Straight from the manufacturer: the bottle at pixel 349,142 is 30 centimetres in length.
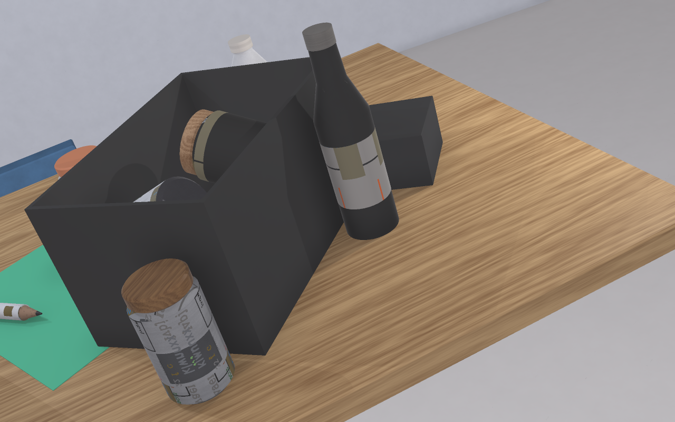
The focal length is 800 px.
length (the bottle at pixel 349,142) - 30 centimetres
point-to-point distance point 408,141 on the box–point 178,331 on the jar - 46.7 centimetres
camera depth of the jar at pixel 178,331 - 85.5 centimetres
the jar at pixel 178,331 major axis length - 16.7 centimetres
